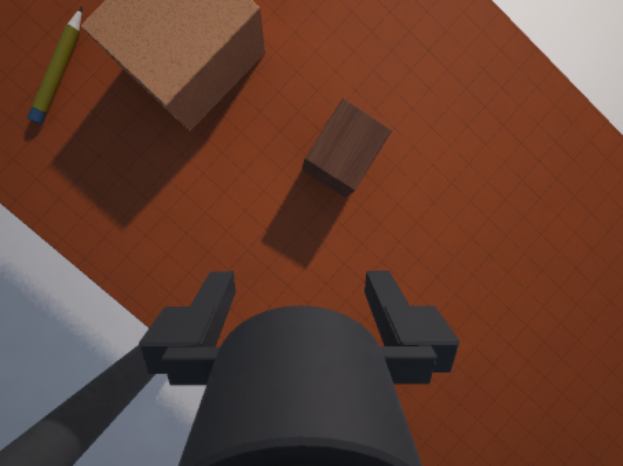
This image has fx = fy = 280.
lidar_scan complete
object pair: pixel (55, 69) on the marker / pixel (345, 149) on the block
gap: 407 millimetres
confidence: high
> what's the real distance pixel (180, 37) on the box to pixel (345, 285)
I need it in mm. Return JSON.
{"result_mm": 379}
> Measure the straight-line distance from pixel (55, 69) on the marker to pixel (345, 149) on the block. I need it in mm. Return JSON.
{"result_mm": 407}
